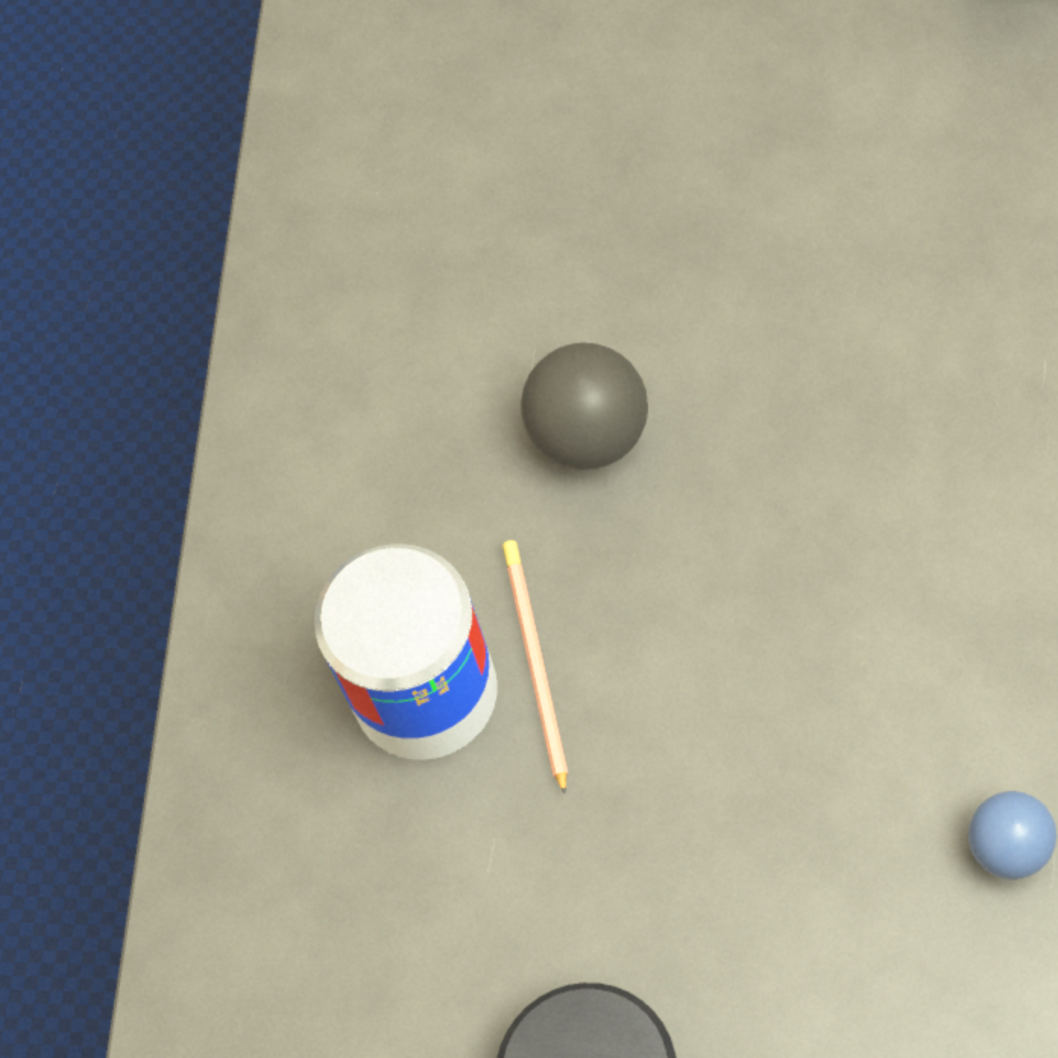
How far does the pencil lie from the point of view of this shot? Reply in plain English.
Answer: Depth: 118 cm.
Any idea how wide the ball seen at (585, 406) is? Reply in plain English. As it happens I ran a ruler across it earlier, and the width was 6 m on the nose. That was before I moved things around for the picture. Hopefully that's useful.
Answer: I think there's been a mix-up: it looks like 6 cm, not 6 m.
